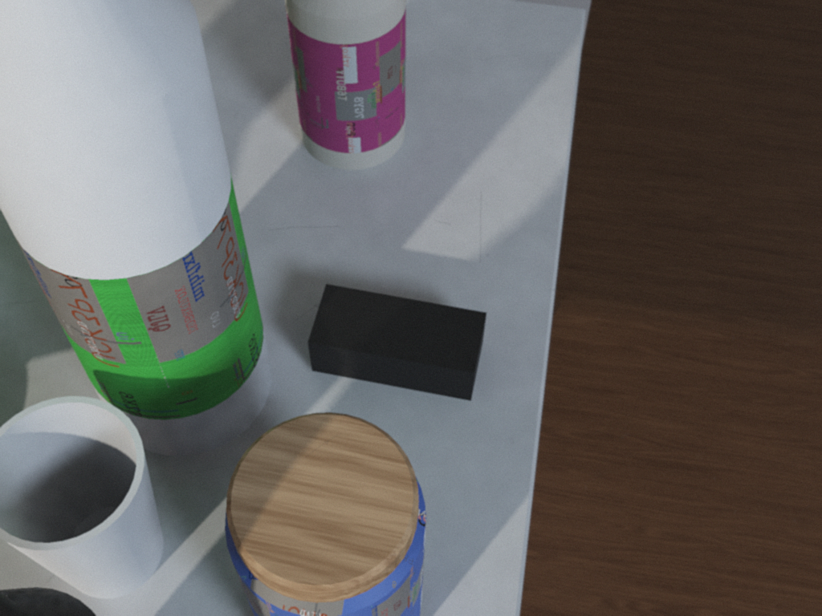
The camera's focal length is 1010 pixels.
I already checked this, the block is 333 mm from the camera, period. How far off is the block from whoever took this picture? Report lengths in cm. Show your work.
Distance from the camera = 33.3 cm (given)
So the depth is 33.3 cm.
